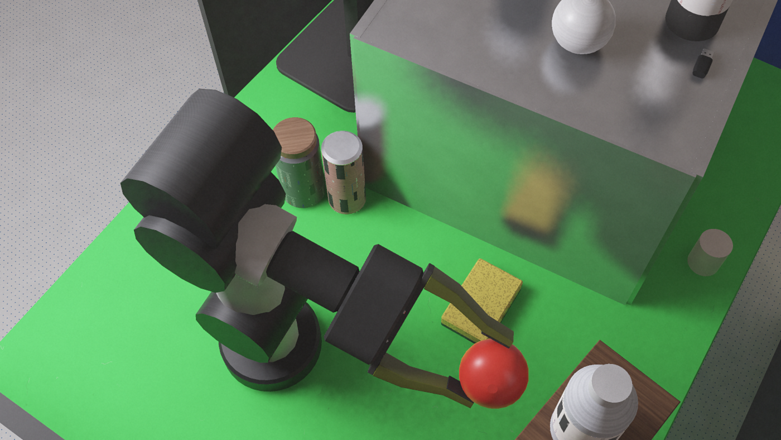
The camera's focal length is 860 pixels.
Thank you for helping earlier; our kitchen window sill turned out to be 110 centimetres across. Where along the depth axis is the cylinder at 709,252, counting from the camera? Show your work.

Physical size: about 4.1 cm
Endpoints: (696, 242), (723, 261)
Size in the image = sqrt((723 - 696)^2 + (261 - 242)^2) = 33 px
Depth = focal length * physical size / size in the image = 860 * 4.1 / 33 = 106.8 cm
